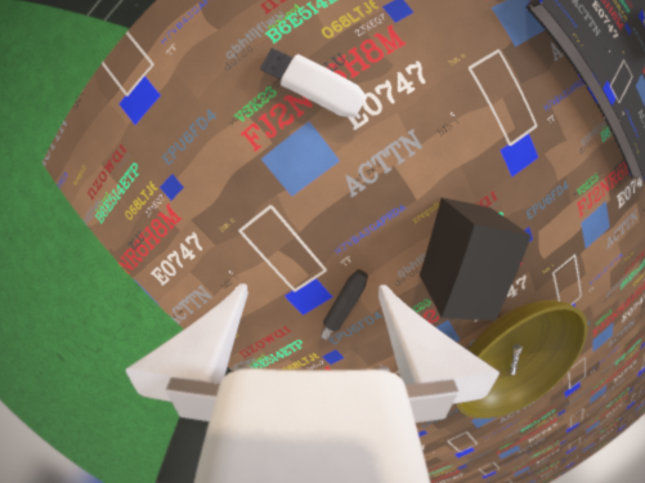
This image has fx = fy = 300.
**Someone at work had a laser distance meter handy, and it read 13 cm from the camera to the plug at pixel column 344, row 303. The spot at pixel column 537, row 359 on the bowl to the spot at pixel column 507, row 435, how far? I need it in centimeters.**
12.7 cm

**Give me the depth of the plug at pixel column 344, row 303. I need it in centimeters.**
13 cm

